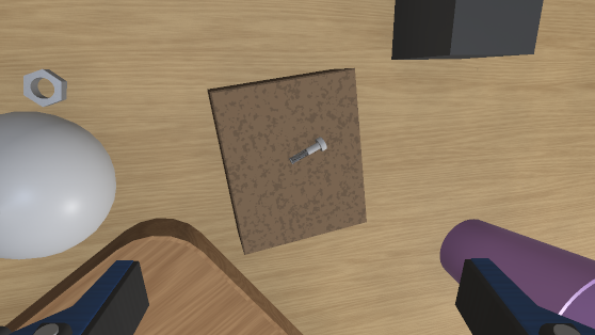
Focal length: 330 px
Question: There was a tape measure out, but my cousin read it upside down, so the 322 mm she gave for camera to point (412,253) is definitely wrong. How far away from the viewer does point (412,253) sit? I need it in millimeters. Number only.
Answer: 270

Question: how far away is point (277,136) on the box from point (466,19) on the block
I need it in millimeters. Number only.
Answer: 110

